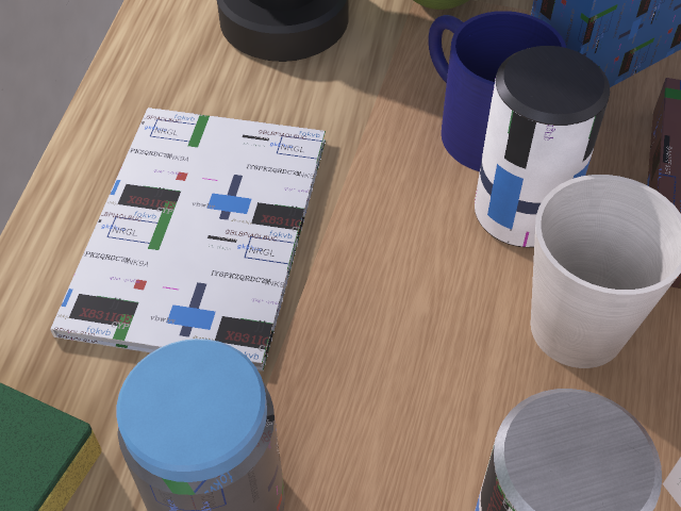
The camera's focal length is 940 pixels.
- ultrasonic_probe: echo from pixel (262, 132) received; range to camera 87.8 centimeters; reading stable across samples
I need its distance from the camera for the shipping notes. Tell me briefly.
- The camera sees pixel (262, 132) at a depth of 87.8 centimeters.
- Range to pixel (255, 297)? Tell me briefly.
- Relative to the camera, pixel (255, 297) sits at a depth of 76.6 centimeters.
